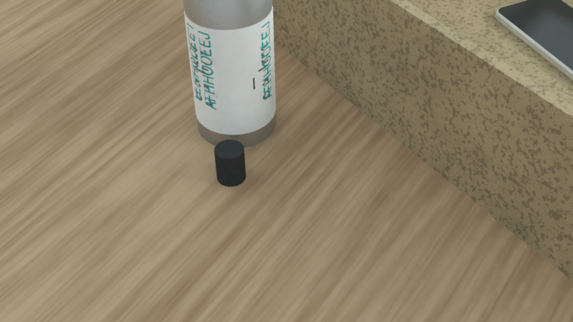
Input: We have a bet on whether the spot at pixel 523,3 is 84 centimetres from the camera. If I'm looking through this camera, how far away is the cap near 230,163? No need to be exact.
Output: 60 centimetres
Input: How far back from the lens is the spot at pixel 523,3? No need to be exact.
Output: 79 centimetres
